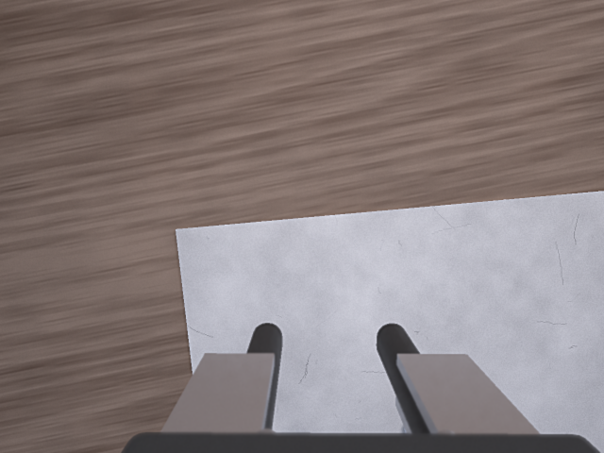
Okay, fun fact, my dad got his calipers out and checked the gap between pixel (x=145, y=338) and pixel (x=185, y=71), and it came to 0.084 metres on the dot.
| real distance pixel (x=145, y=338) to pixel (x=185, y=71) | 0.084 metres |
